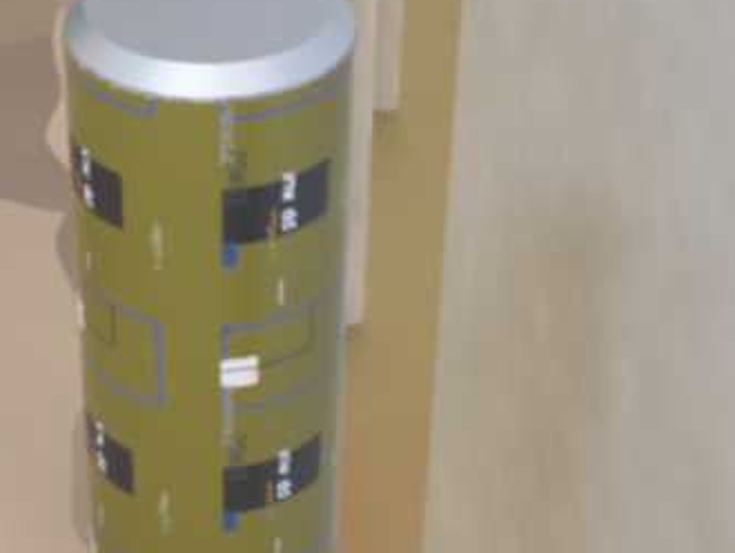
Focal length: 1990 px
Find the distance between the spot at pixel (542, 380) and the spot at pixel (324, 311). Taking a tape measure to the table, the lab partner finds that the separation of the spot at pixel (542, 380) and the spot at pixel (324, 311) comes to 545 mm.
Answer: Straight line: 545 mm.
